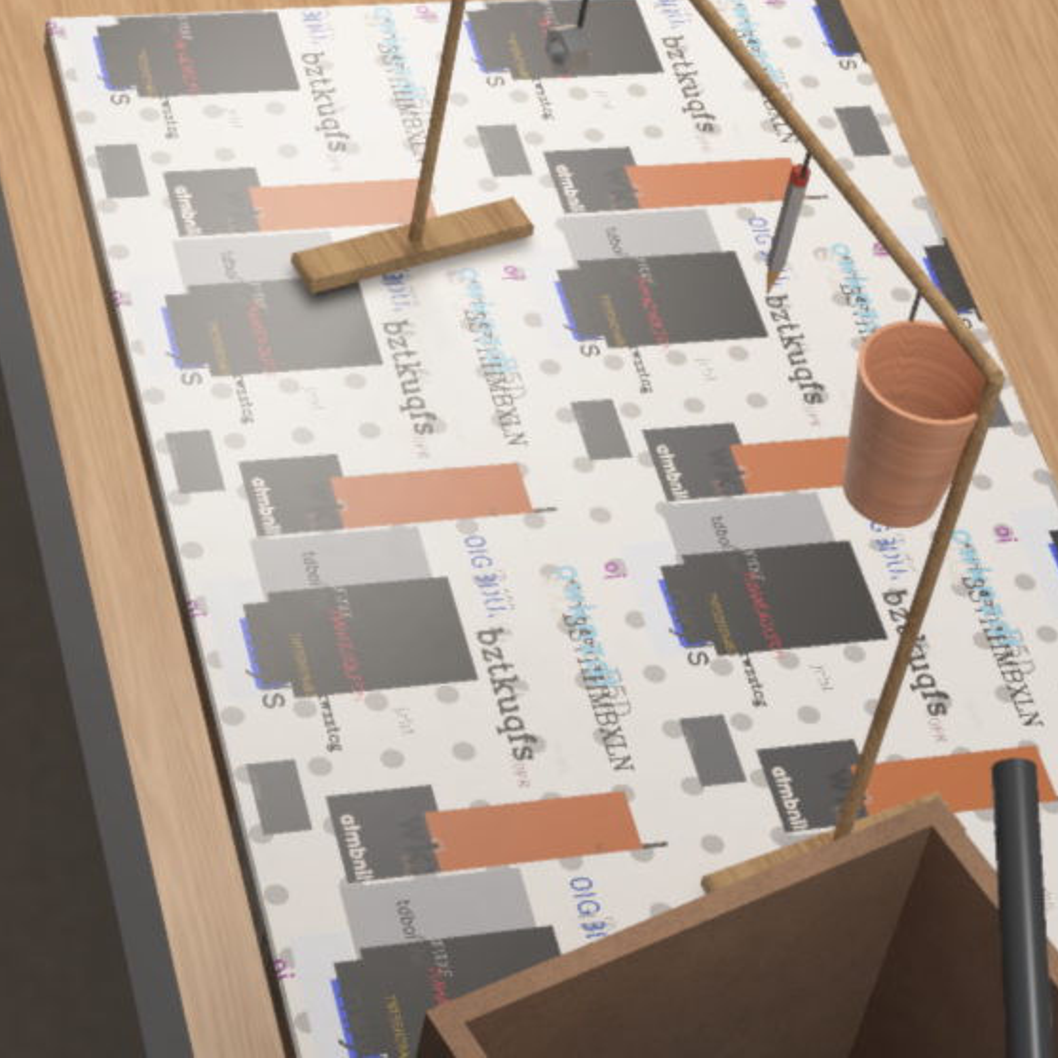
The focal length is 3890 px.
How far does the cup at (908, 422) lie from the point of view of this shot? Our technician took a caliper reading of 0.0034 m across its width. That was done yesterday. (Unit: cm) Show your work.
0.0034 m can't be right, so I'll go by the picture.
Physical size ≈ 6.0 cm
Opposite edges: (852, 417), (969, 432)
Size in pixels = sqrt((969 - 852)^2 + (432 - 417)^2) = 118 px
Distance from the camera = focal length * physical size / size in pixels = 3890 * 6.0 / 118 = 197.8 cm
